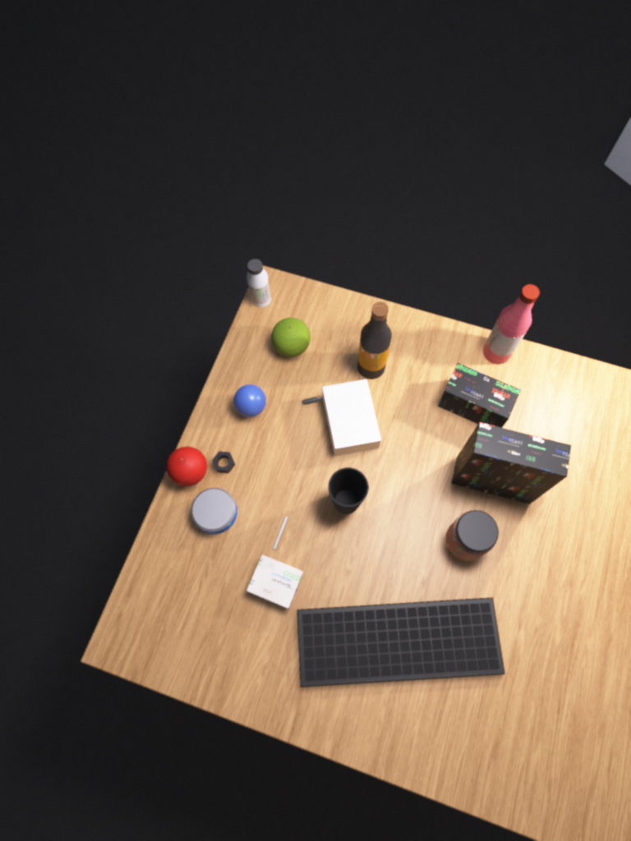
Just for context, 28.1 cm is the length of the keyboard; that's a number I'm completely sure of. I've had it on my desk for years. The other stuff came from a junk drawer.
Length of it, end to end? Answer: 28.1 cm
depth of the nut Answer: 96.2 cm
